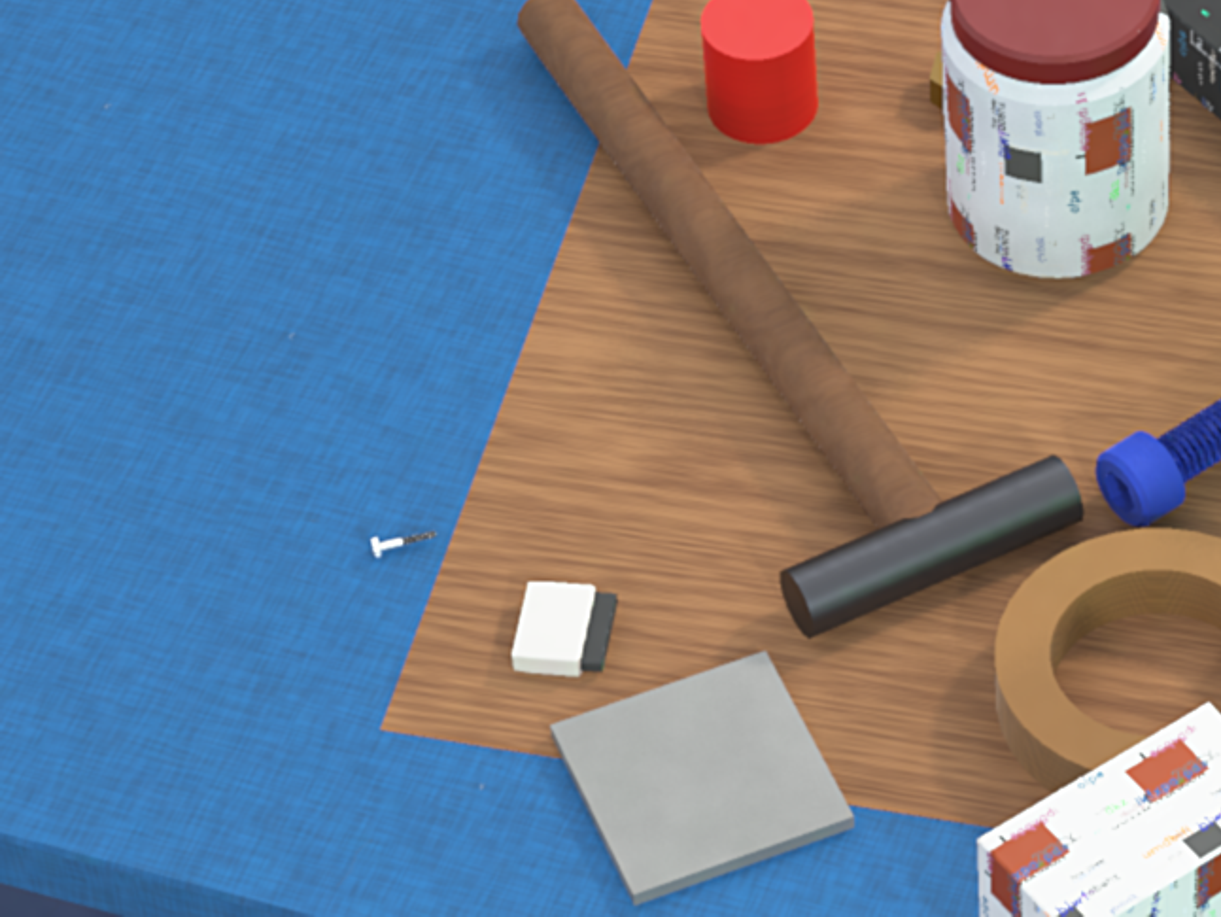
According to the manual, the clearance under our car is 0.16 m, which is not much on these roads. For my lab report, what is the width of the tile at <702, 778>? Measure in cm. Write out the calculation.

Distance ≈ 195.7 cm
Edges: (590, 816), (811, 737)
Size in pixels = √((811 − 590)² + (816 − 737)²) = 235 px
Focal length ≈ 5620 px
Actual size = distance × size in pixels ÷ focal length = 195.7 × 235 ÷ 5620 = 8.2 cm
